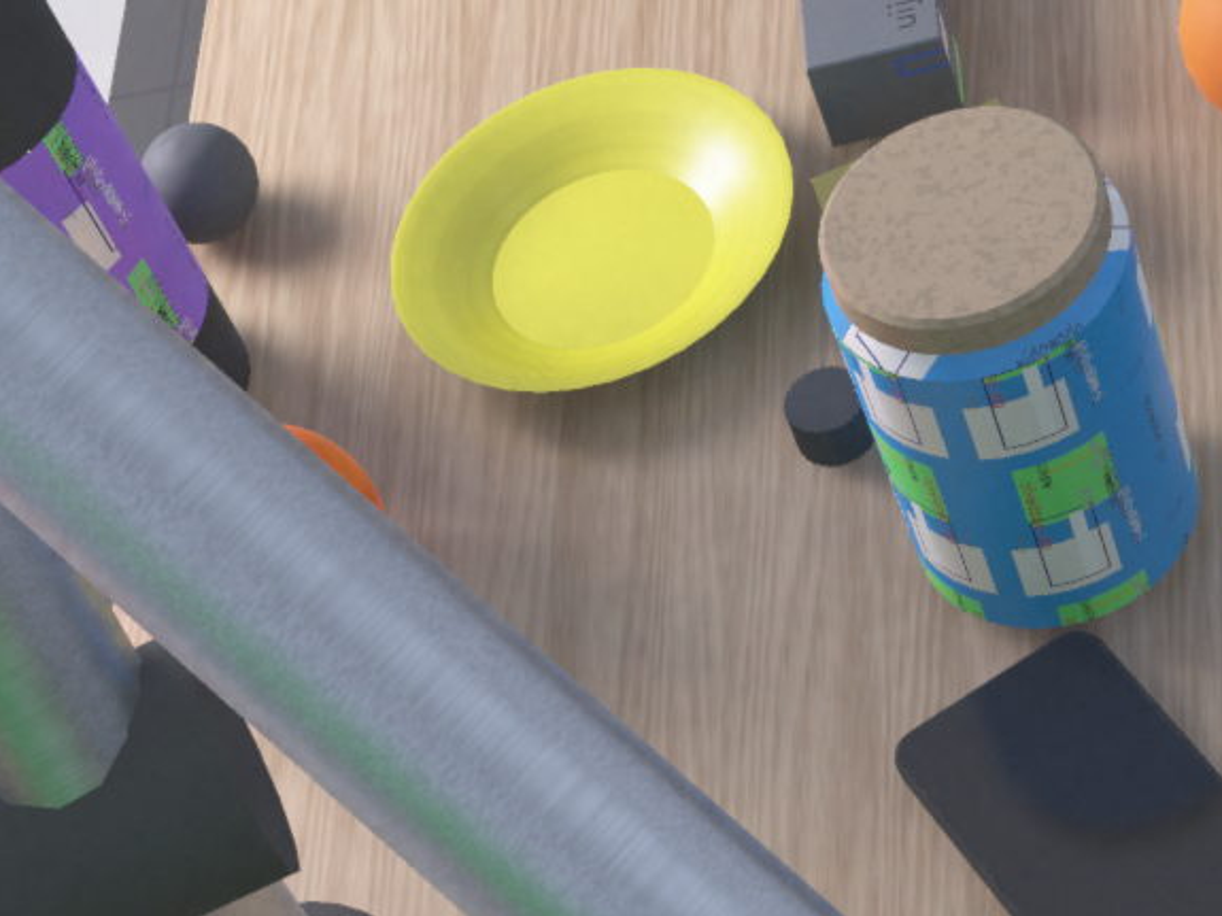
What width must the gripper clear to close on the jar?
8.4 centimetres wide.
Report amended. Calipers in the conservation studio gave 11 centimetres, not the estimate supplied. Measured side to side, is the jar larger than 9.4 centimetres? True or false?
true
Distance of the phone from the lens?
Depth: 135 centimetres.
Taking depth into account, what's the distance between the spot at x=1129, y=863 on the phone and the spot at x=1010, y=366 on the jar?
I get 19.2 centimetres.
